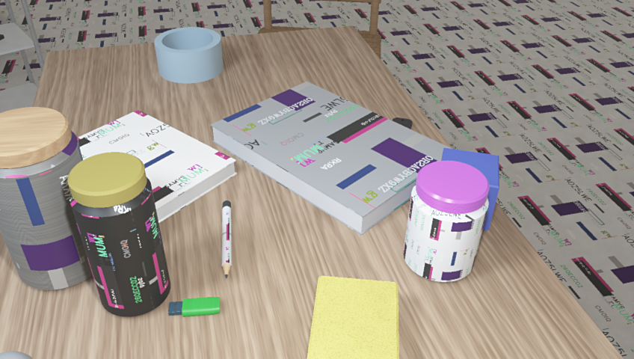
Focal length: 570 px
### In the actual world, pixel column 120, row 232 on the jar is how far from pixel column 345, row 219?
Around 24 centimetres.

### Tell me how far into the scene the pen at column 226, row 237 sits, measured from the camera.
Depth: 56.5 centimetres.

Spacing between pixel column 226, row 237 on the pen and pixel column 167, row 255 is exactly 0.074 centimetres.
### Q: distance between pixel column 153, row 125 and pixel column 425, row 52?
Roughly 251.7 centimetres.

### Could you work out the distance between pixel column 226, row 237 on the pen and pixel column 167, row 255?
Roughly 6 centimetres. The 0.074 centimetres figure must have the wrong number or unit.

